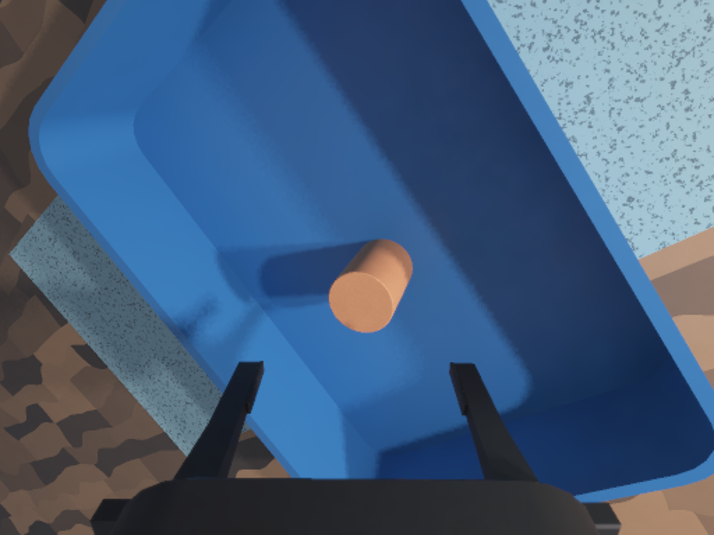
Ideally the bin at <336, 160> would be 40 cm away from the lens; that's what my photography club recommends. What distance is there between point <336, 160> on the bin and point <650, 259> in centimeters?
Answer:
Approximately 15.7 cm.
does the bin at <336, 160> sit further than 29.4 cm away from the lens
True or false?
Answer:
False.
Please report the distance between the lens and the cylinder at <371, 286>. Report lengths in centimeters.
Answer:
Approximately 20.1 cm.
